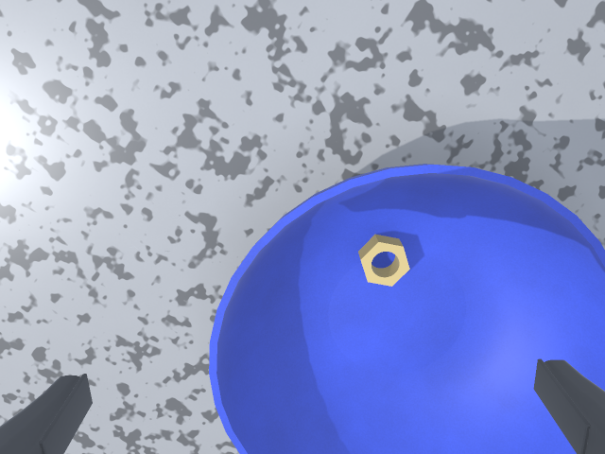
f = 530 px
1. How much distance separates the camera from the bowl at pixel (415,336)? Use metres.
0.255
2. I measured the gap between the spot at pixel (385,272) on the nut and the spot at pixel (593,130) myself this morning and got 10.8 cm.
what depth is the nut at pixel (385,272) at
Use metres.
0.237
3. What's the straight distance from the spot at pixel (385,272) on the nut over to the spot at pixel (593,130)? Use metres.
0.108
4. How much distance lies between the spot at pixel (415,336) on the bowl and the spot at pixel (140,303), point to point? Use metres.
0.132
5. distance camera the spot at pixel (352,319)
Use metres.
0.251
